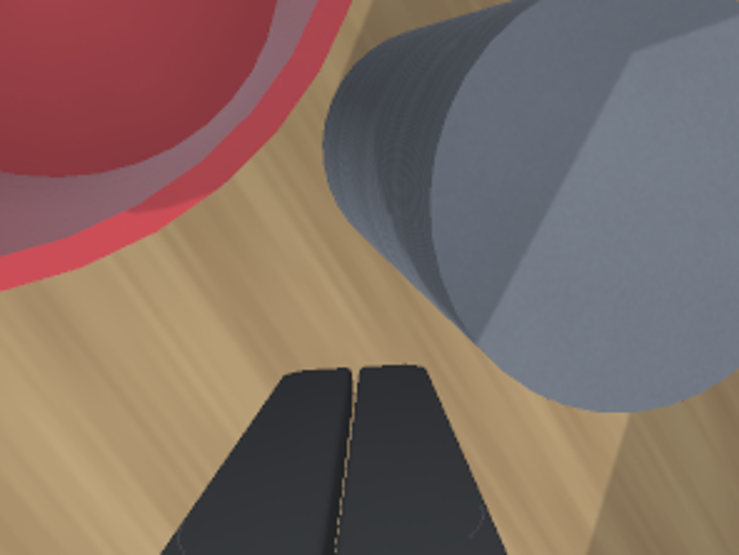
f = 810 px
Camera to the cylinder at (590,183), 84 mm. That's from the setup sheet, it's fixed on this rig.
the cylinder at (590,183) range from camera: 84 mm
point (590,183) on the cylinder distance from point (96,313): 106 mm
